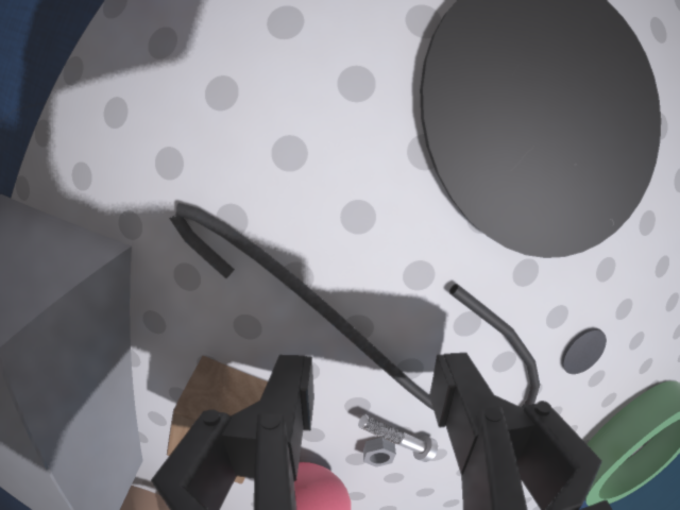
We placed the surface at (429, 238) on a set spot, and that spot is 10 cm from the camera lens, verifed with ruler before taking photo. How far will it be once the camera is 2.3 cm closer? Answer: That comes to 7.7 cm.
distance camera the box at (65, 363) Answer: 7.3 cm from the camera.
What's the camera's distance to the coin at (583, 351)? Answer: The camera is 11.4 cm from the coin at (583, 351).
